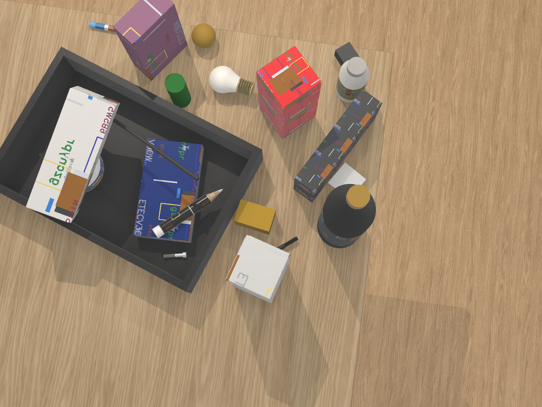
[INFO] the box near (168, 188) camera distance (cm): 121.3
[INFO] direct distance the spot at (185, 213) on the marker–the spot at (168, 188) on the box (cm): 5.6
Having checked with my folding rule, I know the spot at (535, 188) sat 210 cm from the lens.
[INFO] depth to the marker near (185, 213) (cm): 119
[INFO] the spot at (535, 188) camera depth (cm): 210
